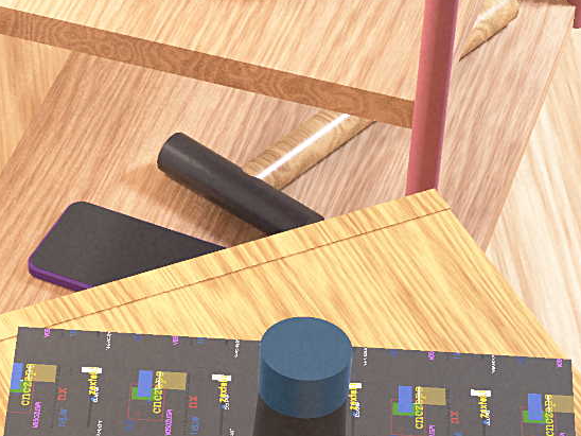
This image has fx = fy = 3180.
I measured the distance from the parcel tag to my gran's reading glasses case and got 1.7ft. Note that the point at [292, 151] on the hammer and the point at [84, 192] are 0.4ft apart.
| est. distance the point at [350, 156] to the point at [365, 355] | 2.1ft |
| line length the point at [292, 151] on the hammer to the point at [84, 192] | 0.4ft |
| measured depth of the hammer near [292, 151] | 6ft |
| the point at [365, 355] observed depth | 4.1ft |
